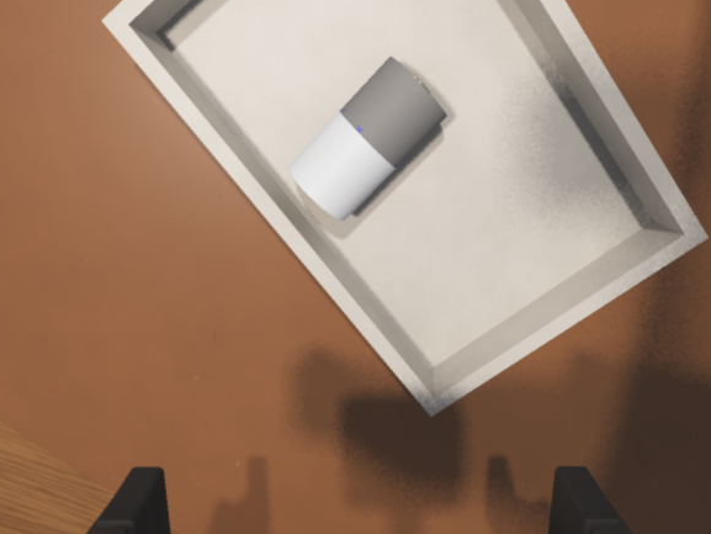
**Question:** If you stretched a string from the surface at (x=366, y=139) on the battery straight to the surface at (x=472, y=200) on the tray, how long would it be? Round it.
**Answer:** It comes to 0.07 meters.

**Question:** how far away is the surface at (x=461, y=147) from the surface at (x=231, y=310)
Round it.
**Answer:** I'd say 0.14 meters.

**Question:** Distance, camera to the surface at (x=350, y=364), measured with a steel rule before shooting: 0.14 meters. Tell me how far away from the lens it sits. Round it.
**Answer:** No need to estimate: it's 0.14 meters.

